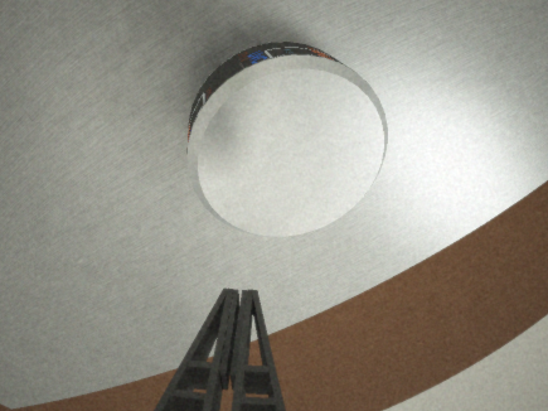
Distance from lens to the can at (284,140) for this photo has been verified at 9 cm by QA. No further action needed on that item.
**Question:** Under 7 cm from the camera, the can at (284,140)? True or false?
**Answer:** False

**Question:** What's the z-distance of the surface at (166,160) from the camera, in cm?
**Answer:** About 11 cm

